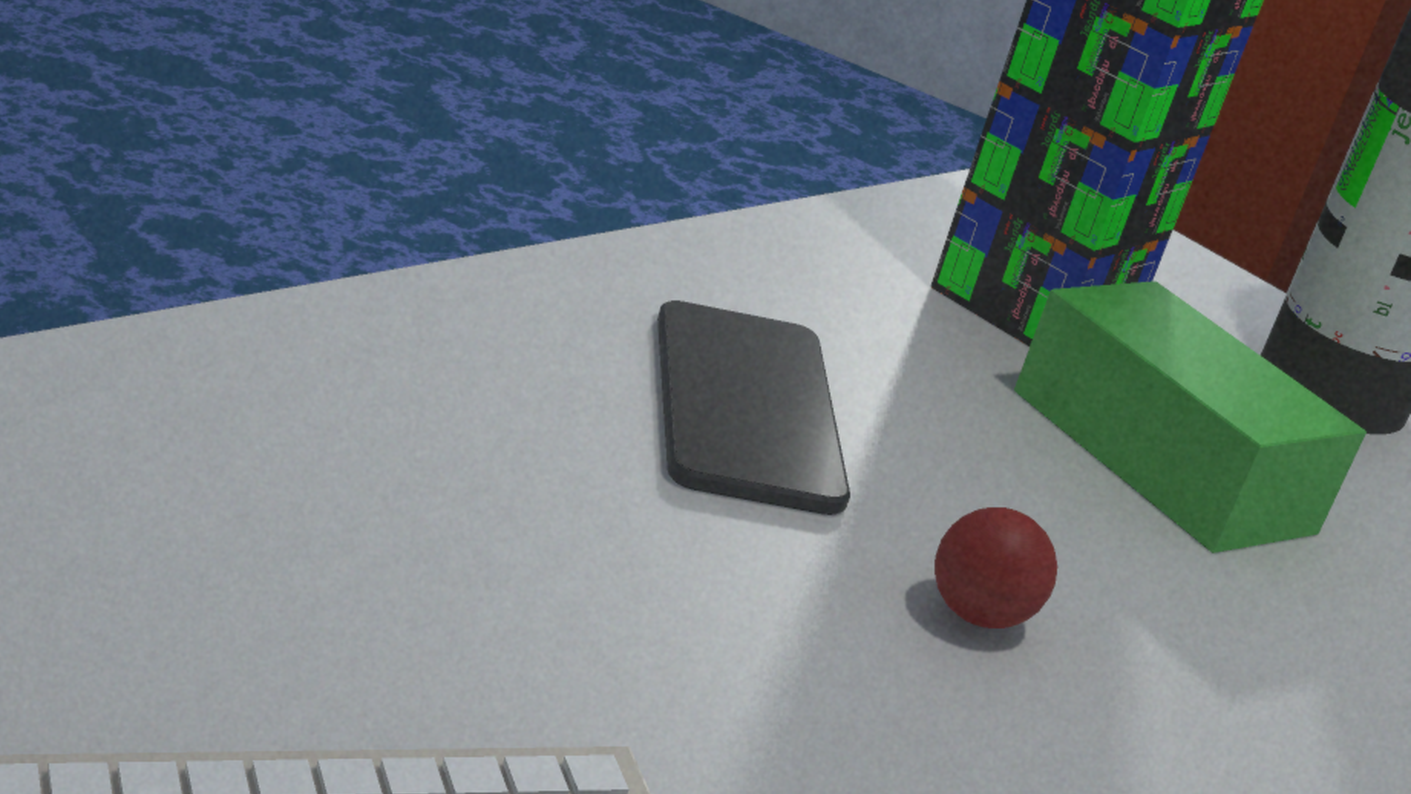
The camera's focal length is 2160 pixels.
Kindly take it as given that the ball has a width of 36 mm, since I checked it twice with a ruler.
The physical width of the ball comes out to 36 mm.
